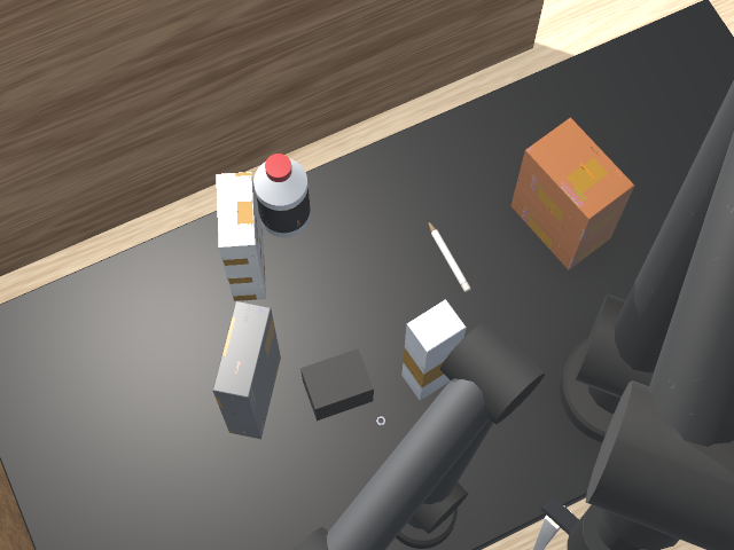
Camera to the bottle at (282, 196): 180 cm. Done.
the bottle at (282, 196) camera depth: 180 cm
